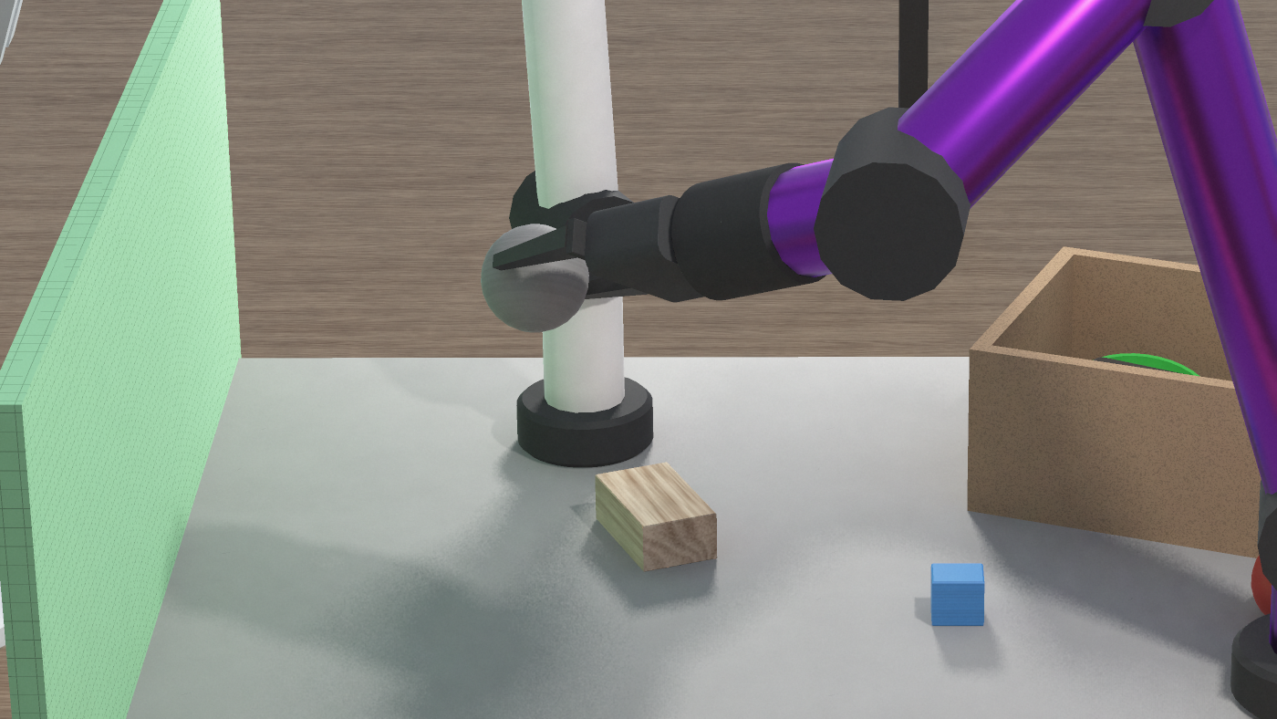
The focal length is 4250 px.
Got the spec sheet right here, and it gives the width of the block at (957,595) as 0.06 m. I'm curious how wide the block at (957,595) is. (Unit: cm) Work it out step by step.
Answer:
Real size ≈ 6.0 cm (from the question)
There's nothing to calculate: the width is 6.0 cm.
